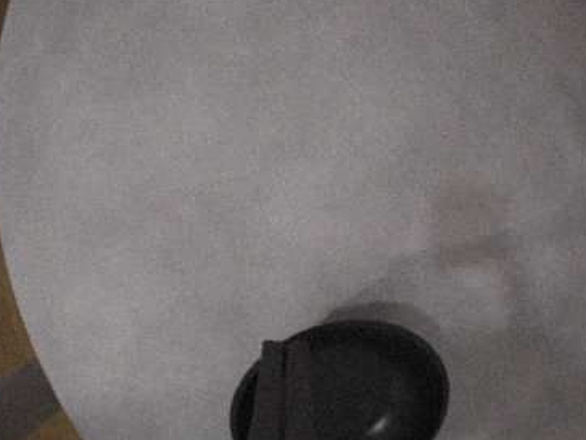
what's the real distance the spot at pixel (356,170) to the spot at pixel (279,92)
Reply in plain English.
Straight-line distance, the spot at pixel (356,170) to the spot at pixel (279,92): 5.3 centimetres.
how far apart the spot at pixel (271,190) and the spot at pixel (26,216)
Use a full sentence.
Going straight from the spot at pixel (271,190) to the spot at pixel (26,216) covers 15.5 centimetres.
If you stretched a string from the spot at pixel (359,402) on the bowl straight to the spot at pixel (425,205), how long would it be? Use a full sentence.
From the spot at pixel (359,402) on the bowl to the spot at pixel (425,205) it is 10.3 centimetres.
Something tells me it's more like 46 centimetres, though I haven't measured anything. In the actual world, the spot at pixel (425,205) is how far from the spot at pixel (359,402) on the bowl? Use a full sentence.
The 3D distance between the spot at pixel (359,402) on the bowl and the spot at pixel (425,205) comes to 10.3 centimetres.
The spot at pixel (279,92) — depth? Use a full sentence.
Seen from the camera, the spot at pixel (279,92) lies at a depth of 13.2 centimetres.
